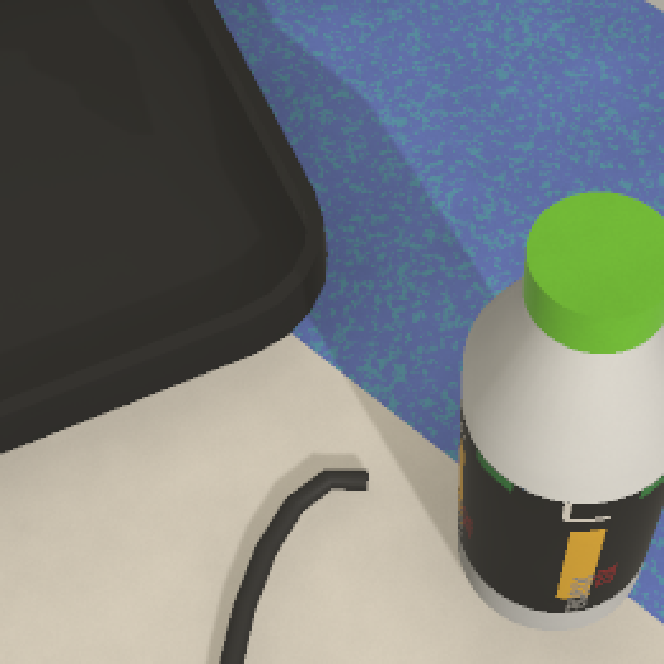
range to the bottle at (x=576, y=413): 25.6 centimeters
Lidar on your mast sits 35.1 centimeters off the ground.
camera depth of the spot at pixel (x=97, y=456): 38.8 centimeters
